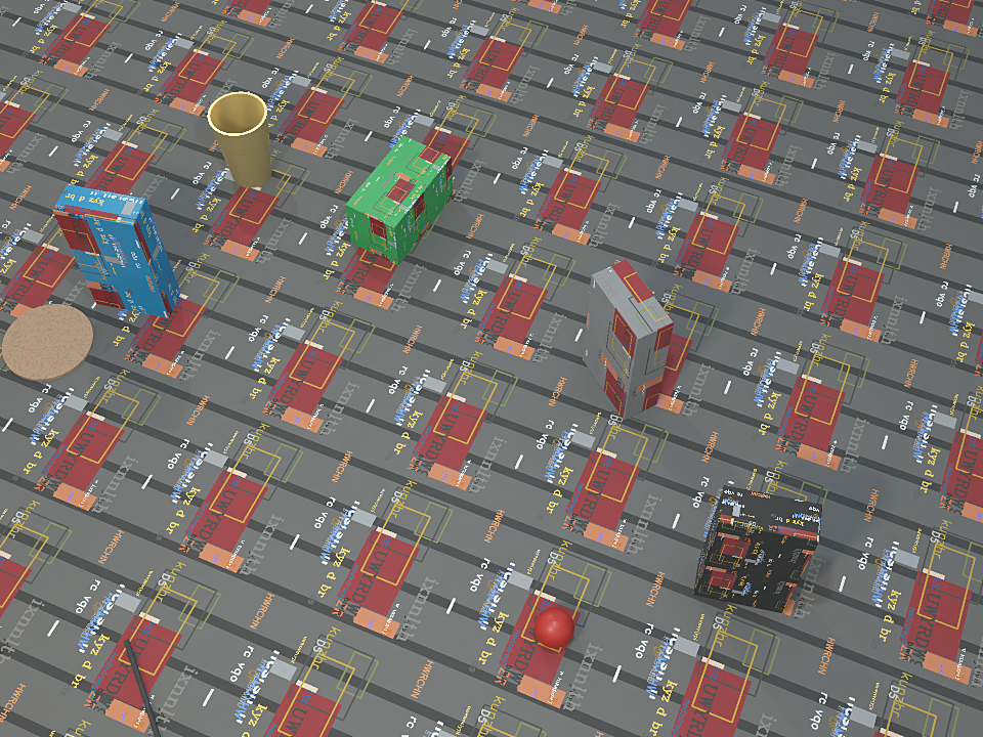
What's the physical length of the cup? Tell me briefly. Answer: Around 115 mm long.
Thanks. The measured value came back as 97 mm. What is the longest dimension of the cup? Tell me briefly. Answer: It's 97 mm long.
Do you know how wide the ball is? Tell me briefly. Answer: 32 mm
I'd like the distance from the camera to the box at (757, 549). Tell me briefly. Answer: 974 mm.
